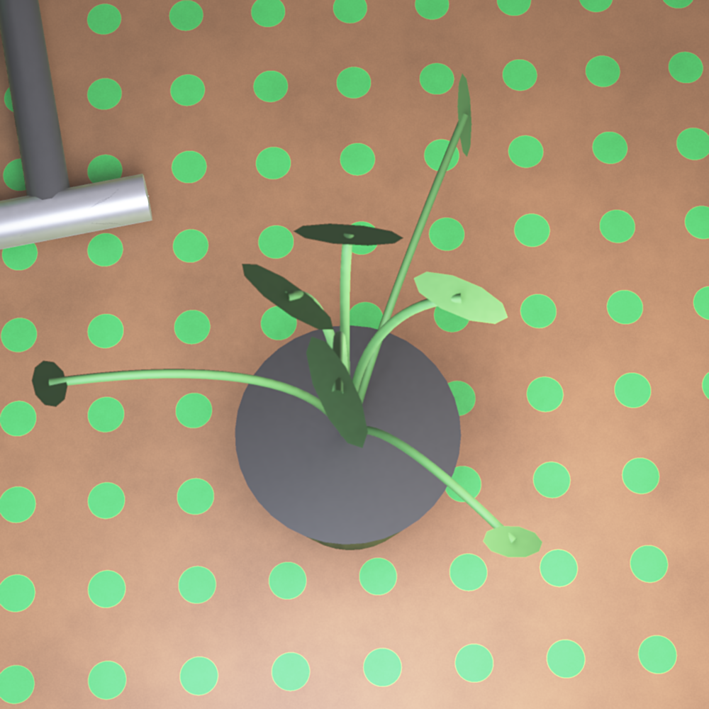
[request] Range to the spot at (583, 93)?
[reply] 42.2 in
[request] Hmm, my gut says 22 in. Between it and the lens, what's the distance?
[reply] 42.2 in
